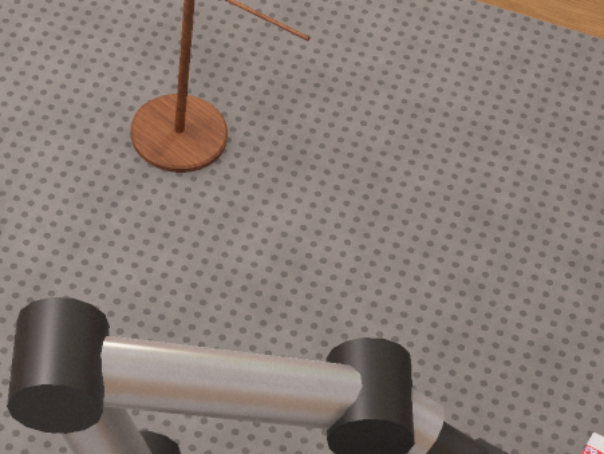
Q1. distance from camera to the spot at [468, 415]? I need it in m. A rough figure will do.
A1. ~2.2 m

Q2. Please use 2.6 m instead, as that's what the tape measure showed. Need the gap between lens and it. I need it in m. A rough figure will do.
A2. 2.6 m

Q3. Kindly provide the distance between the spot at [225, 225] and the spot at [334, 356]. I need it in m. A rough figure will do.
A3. ~0.6 m

